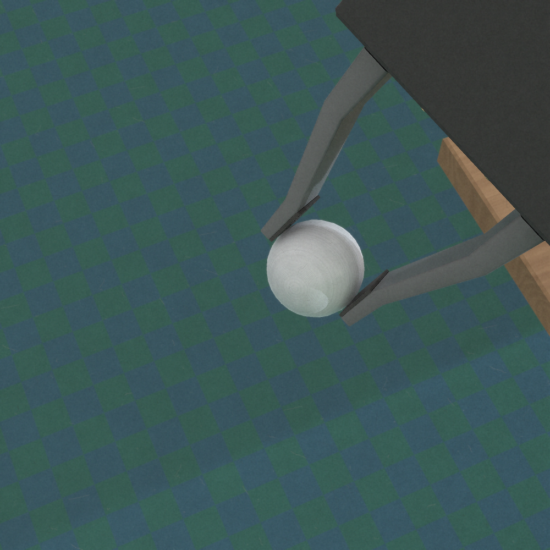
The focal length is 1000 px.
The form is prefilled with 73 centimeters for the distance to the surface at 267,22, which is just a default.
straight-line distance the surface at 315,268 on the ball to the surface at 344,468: 106 centimeters.
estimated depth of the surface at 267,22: 185 centimeters.
